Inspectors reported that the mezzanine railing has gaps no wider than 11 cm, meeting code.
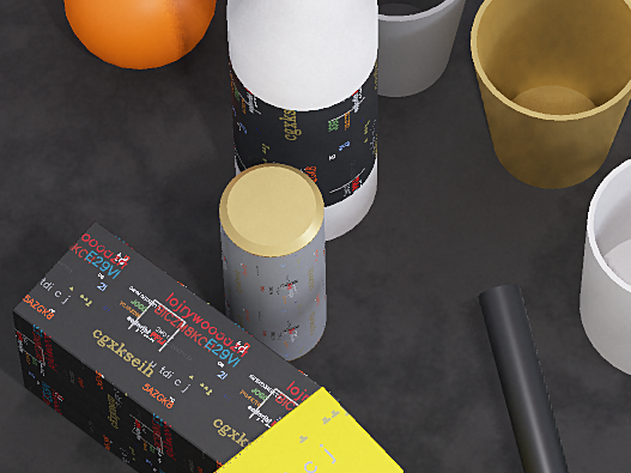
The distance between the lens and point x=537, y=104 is 246 cm.
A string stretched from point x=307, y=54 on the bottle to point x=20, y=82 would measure 27 cm.
